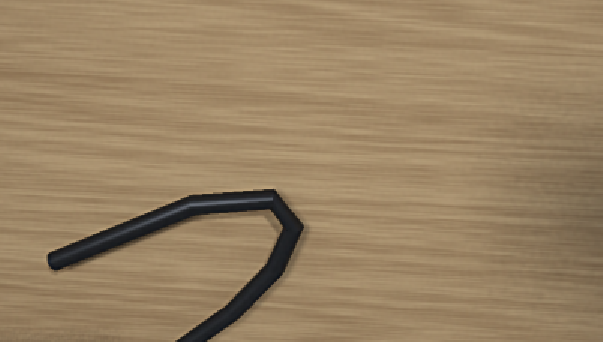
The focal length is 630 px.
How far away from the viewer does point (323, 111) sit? Looks like 12.1 cm.
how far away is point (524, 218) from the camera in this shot 13 cm or so.
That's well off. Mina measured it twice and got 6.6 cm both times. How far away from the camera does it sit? It's 6.6 cm away.
